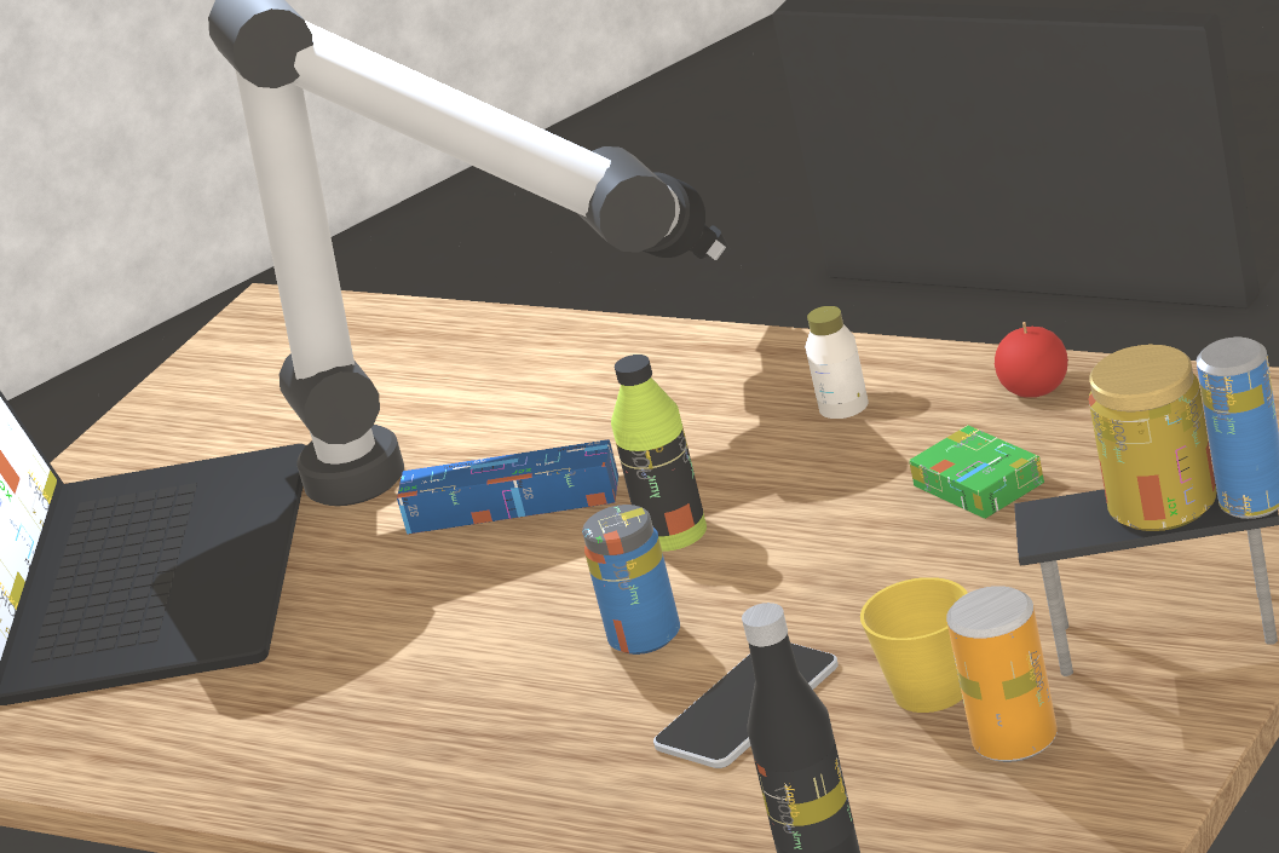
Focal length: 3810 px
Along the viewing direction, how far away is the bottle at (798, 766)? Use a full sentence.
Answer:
The camera sees the bottle at (798, 766) at a depth of 2.73 metres.
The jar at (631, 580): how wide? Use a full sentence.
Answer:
The true width of the jar at (631, 580) is 0.06 metres.
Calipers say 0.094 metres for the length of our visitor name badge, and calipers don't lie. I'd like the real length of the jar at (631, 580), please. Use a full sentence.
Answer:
The longest visible dimension of the jar at (631, 580) is 0.12 metres.
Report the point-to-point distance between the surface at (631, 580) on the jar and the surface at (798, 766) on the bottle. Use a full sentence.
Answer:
The vector from the surface at (631, 580) on the jar to the surface at (798, 766) on the bottle has a length of 0.39 metres.
